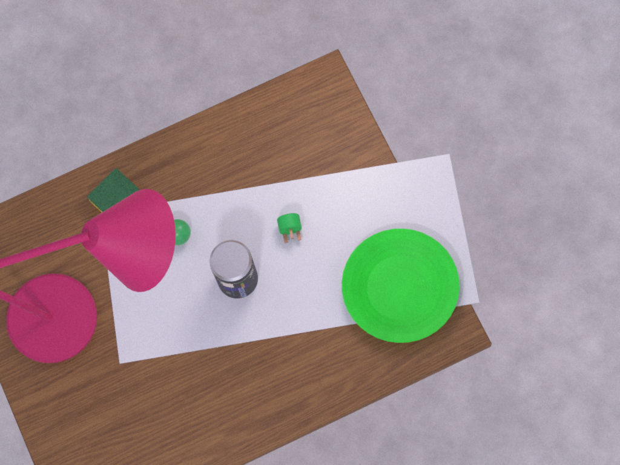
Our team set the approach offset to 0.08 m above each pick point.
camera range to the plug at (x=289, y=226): 2.31 m
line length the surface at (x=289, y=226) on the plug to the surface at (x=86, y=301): 0.35 m
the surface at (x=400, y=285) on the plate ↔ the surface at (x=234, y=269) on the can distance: 0.28 m
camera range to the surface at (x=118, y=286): 2.34 m
